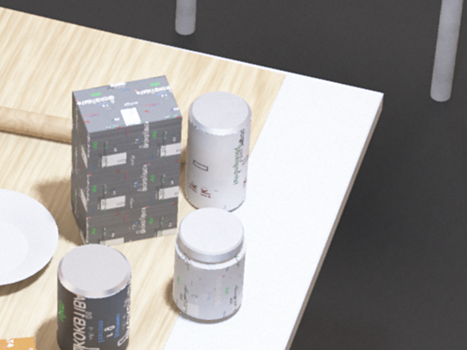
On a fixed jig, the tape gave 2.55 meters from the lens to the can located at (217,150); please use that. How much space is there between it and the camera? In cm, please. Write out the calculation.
Depth = 255.0 cm, as given
So the depth is 255.0 cm.
